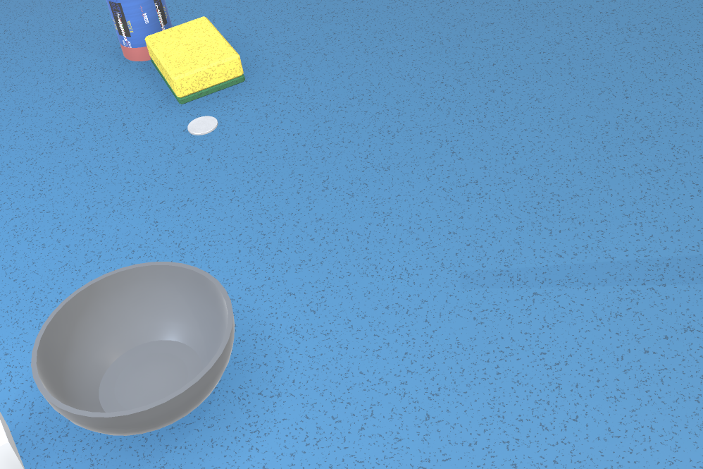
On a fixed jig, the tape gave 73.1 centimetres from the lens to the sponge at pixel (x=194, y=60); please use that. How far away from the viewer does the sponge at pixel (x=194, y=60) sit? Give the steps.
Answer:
Distance from the camera = 73.1 cm (from the question)
Answer: 73.1 cm
